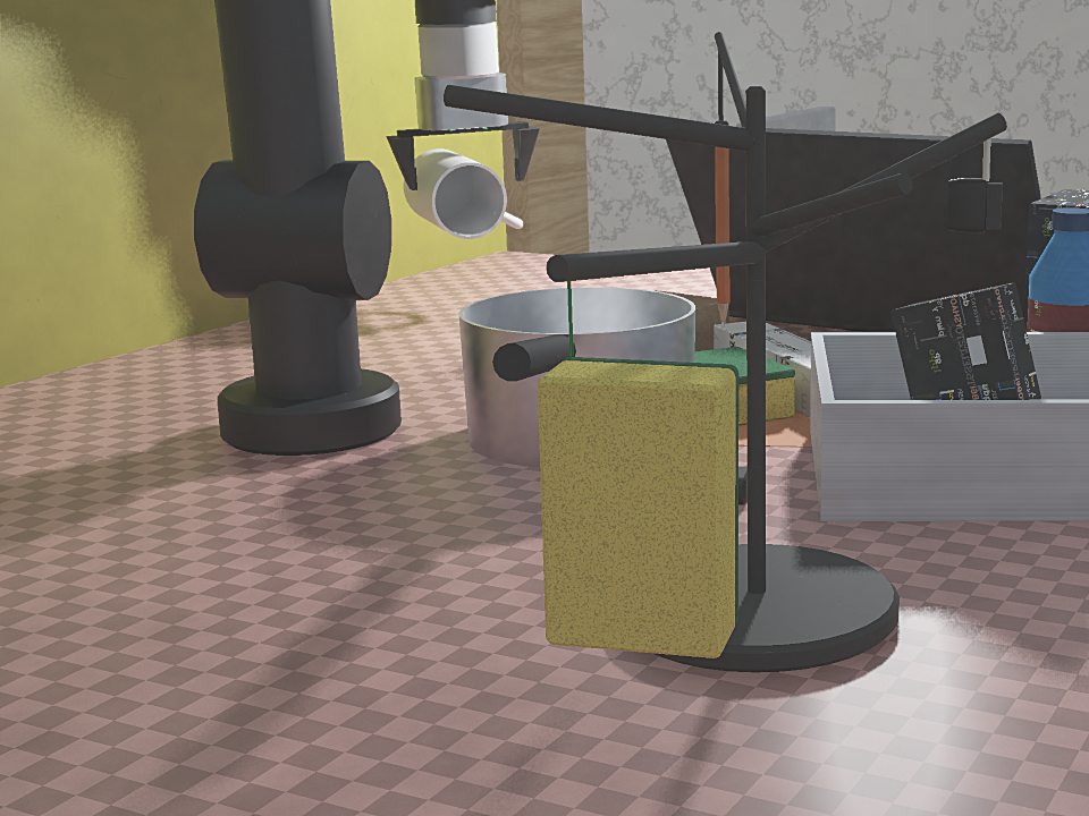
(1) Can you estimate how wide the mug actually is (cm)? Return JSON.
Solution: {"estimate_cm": 7.6}
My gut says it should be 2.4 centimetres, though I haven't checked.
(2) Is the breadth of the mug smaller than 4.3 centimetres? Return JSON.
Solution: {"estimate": false}
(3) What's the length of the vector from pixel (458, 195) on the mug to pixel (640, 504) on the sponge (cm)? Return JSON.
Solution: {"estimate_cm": 103.2}
